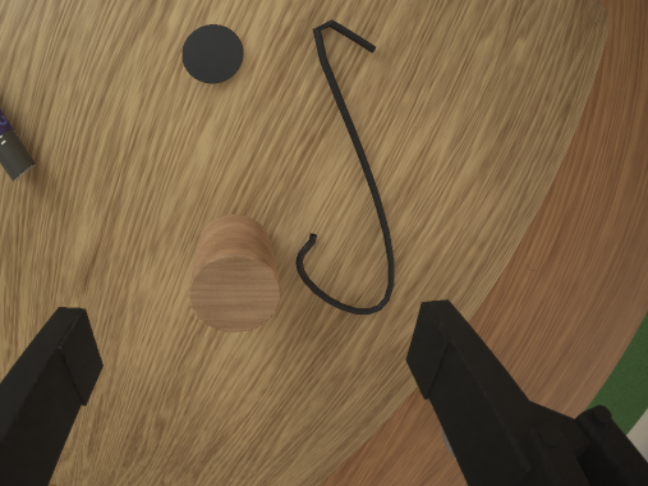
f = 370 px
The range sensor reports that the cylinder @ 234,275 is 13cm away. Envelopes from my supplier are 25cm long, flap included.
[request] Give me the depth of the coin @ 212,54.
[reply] ~13.2cm
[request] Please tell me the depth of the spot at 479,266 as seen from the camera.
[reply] ~21.2cm
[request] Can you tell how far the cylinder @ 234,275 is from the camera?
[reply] 13cm
